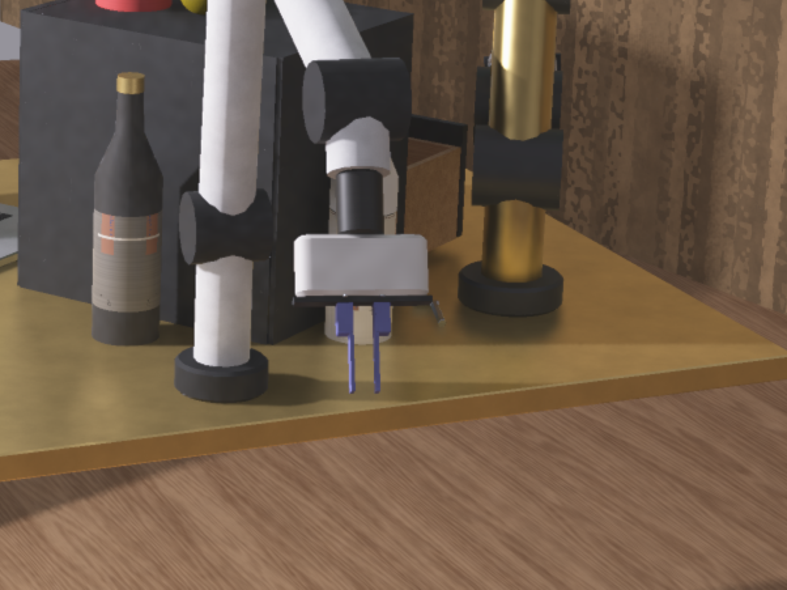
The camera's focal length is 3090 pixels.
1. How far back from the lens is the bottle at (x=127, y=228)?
I'd estimate 3.4m.
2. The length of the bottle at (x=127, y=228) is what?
0.31m, roughly.
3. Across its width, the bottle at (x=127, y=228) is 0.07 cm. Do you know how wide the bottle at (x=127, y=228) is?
It looks closer to 0.07m, so I'd double-check that 0.07 cm.
